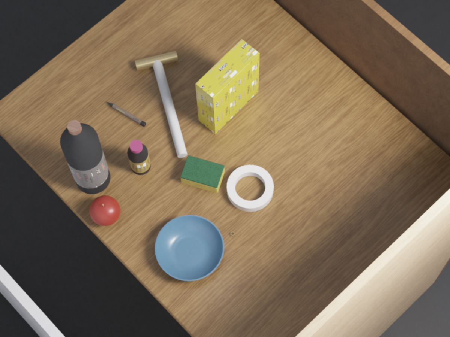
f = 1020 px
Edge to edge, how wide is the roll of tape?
0.4 ft
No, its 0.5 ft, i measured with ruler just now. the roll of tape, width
0.5 ft
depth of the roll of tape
11 ft
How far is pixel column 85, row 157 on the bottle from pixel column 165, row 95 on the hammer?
1.6 ft
